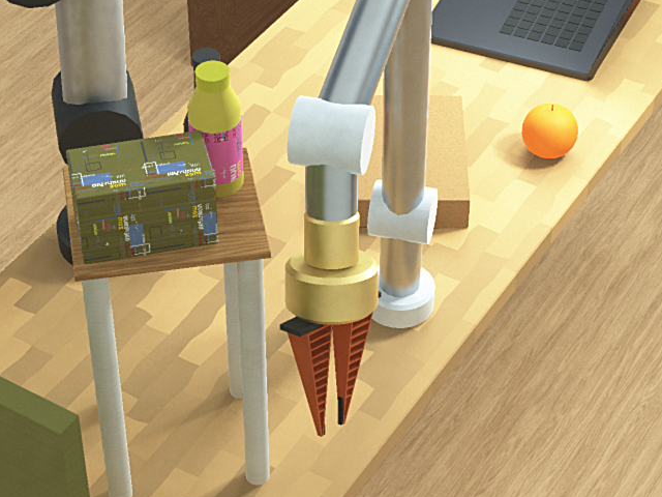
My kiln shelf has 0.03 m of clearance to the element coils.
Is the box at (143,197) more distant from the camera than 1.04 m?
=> Yes.
